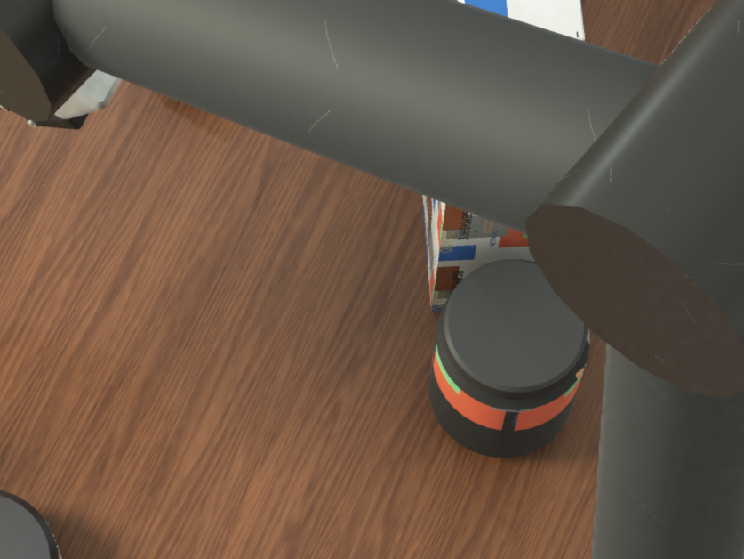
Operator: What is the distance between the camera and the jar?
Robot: About 114.1 centimeters from the camera.
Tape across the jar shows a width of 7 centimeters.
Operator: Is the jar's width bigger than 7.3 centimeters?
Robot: nope
